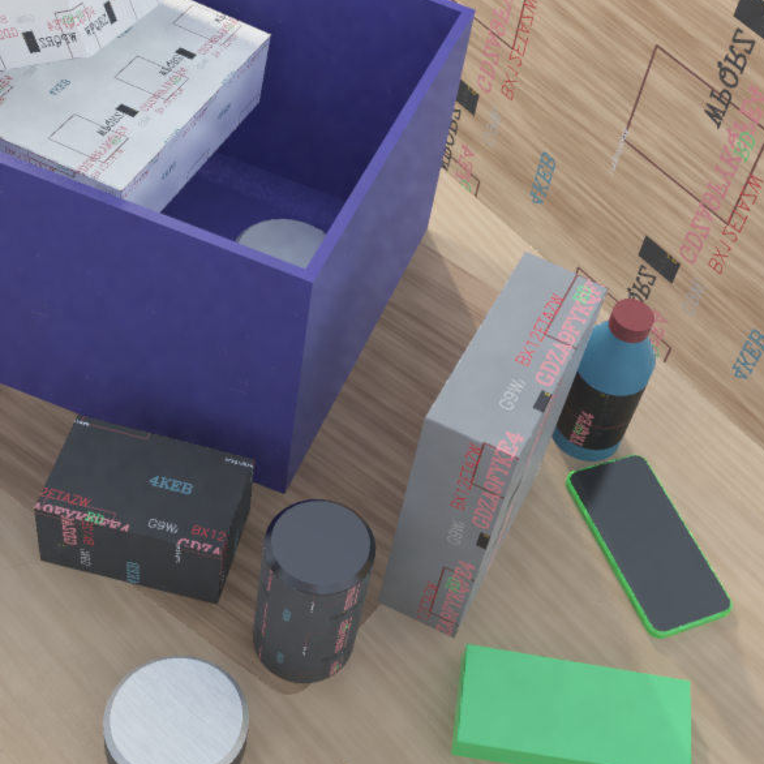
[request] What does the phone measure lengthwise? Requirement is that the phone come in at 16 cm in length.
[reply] 14.4 cm
